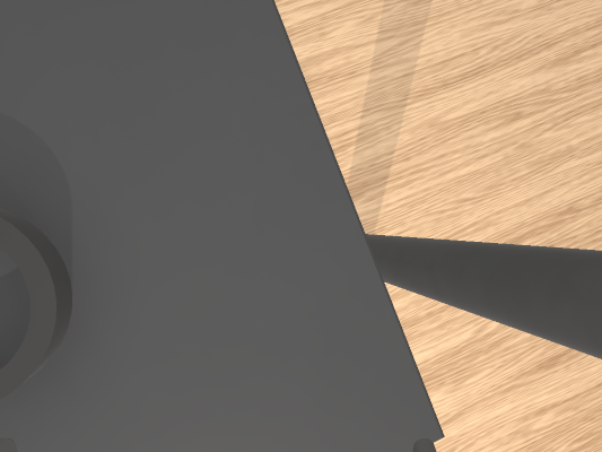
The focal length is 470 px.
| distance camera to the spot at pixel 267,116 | 258 mm. |
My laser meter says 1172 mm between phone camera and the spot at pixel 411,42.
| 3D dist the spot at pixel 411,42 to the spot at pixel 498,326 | 758 mm. |
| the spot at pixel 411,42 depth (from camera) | 1172 mm. |
